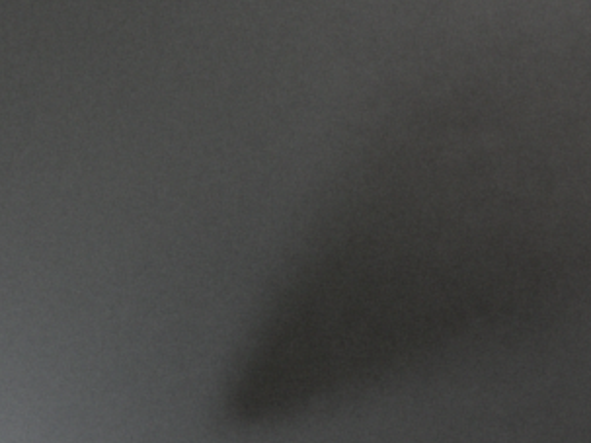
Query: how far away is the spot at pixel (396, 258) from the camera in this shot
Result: 11.4 cm.
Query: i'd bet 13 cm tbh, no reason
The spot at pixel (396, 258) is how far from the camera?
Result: 11.4 cm.
